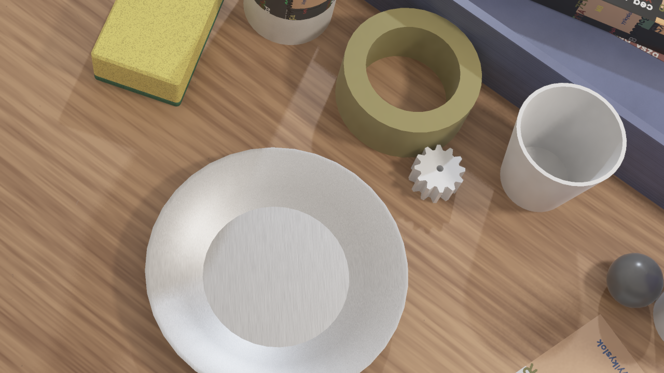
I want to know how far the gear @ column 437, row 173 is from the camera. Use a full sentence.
The gear @ column 437, row 173 is at a depth of 82.7 cm.
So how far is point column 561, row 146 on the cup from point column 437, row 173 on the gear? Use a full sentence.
The segment joining point column 561, row 146 on the cup and point column 437, row 173 on the gear has a length of 11.1 cm.
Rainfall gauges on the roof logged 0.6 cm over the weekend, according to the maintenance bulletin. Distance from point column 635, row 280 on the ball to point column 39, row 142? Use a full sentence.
The segment joining point column 635, row 280 on the ball and point column 39, row 142 has a length of 46.8 cm.
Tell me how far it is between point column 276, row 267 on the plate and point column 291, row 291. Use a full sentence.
The vector from point column 276, row 267 on the plate to point column 291, row 291 has a length of 2.2 cm.
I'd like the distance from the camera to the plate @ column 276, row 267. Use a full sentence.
The depth of the plate @ column 276, row 267 is 80.1 cm.
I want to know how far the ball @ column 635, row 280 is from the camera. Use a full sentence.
Measured from the camera, the ball @ column 635, row 280 is 79.7 cm away.
